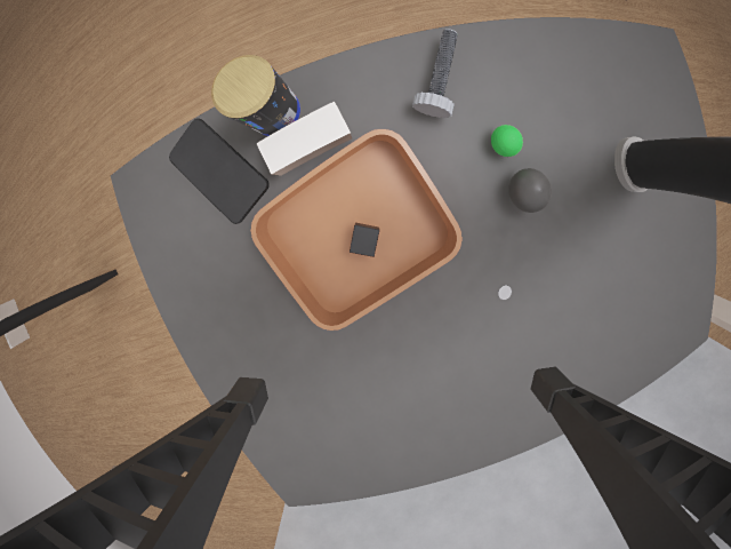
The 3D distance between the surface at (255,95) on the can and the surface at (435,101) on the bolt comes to 19.4 cm.
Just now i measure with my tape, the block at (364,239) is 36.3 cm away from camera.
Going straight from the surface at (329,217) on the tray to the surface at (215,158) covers 17.5 cm.
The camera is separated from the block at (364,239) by 36.3 cm.
